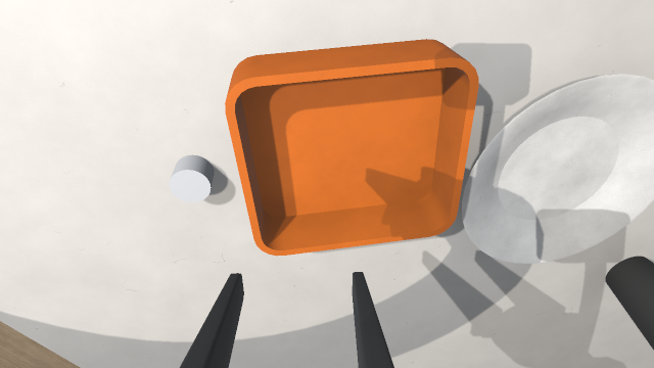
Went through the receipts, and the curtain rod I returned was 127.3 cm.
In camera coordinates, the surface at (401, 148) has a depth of 32.9 cm.
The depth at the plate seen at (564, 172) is 36.4 cm.
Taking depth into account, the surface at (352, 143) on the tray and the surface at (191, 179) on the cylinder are 13.1 cm apart.
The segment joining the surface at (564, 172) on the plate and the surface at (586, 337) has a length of 32.2 cm.
